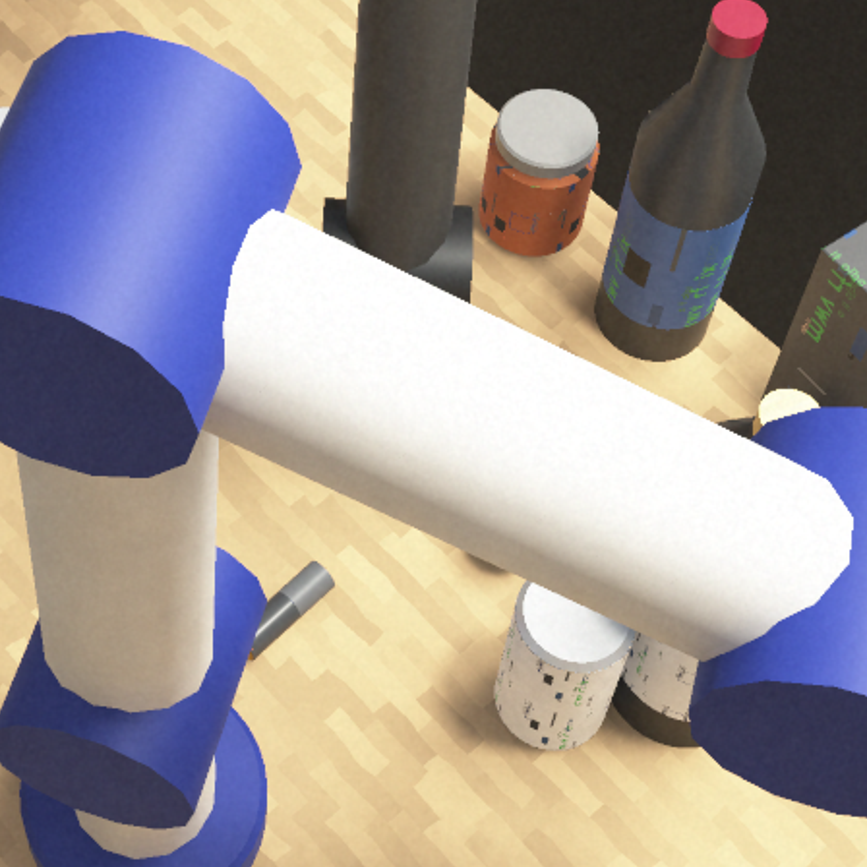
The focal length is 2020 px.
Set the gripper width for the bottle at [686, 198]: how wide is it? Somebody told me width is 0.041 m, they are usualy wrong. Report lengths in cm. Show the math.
Distance from the camera ≈ 120.6 cm
Edge pixels: (631, 158), (752, 199)
Size in pixels = √((752 - 631)² + (199 - 158)²) = 128 px
Real size = distance from the camera · size in pixels / focal length = 120.6 · 128 / 2020 = 7.6 cm
